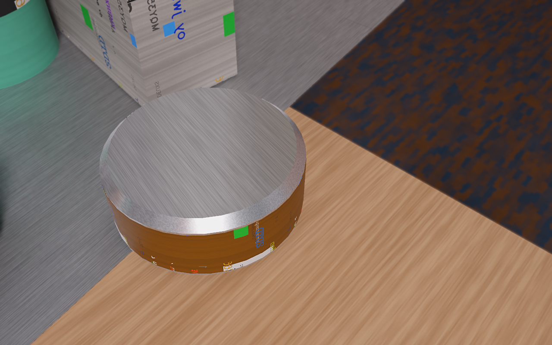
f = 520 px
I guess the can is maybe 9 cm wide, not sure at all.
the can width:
8 cm
